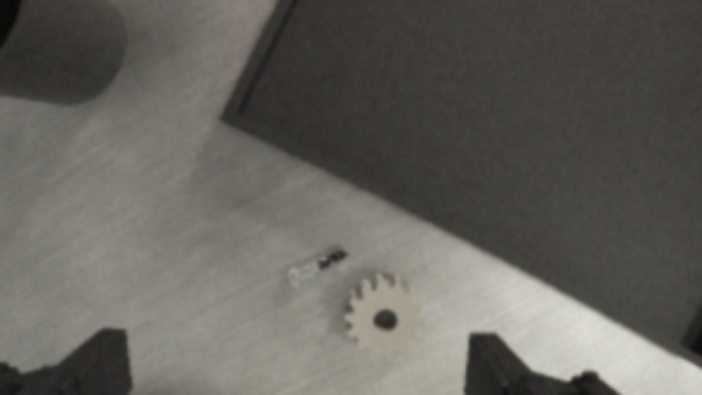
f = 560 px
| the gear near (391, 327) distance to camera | 28cm |
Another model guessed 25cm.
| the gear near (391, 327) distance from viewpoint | 28cm |
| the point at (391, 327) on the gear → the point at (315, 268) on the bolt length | 5cm |
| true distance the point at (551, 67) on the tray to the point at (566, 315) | 13cm |
